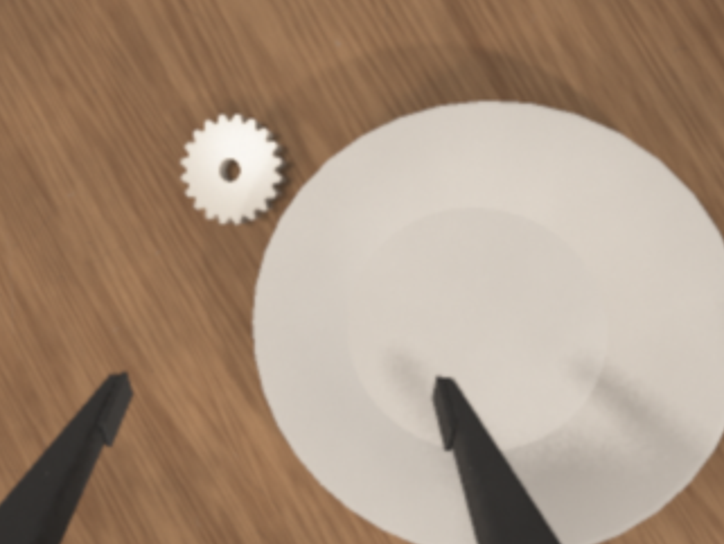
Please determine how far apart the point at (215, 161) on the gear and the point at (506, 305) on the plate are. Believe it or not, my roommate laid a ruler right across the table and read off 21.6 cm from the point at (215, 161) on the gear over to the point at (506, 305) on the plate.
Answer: 21.6 cm
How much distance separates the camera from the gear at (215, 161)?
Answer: Roughly 34.3 cm
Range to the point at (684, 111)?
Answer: Roughly 30.5 cm
